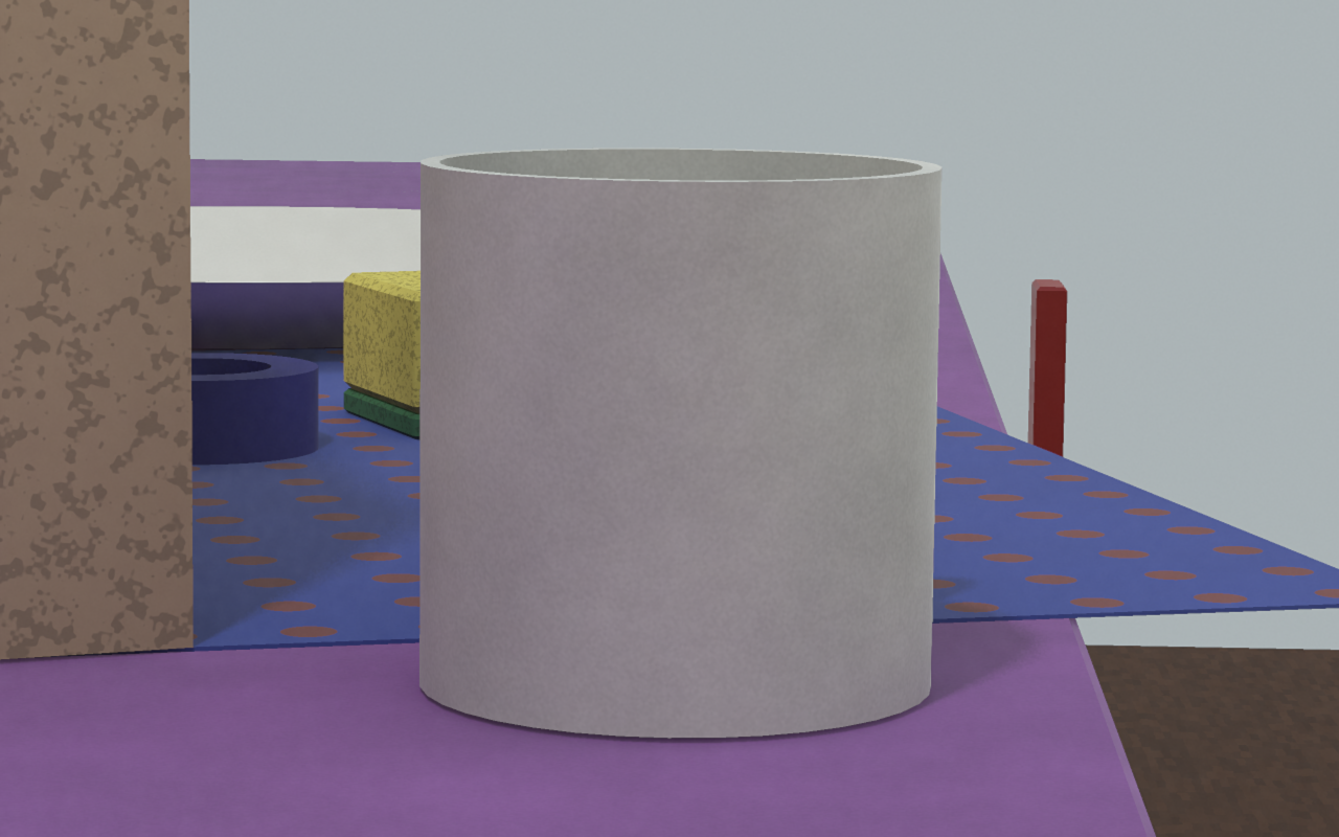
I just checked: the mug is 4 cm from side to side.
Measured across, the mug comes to 4 cm.
